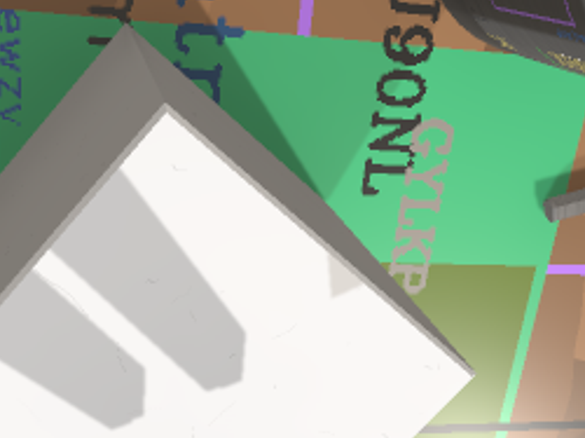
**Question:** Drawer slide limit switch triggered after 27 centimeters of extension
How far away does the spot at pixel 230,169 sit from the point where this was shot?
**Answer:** 11.3 centimeters

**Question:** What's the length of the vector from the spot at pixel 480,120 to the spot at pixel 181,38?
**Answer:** 7.8 centimeters

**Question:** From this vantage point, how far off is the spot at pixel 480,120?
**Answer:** 21.9 centimeters

